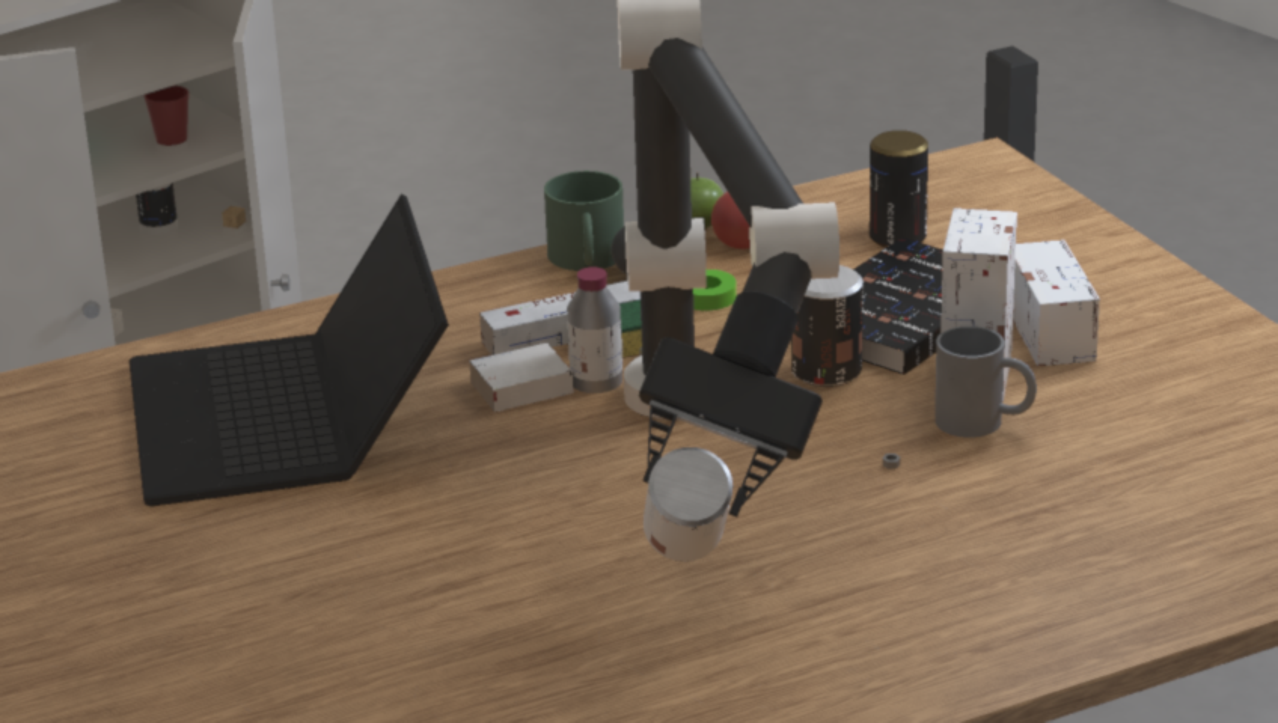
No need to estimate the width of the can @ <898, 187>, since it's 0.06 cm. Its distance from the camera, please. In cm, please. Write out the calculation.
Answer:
0.06 cm can't be right, so I'll go by the picture.
Physical size ≈ 6.4 cm
Opposite edges: (870, 188), (927, 188)
Size in pixels = 927 − 870 = 57 px
Focal length ≈ 2800 px
Depth = focal length × physical size / size in pixels = 2800 × 6.4 / 57 = 314.4 cm
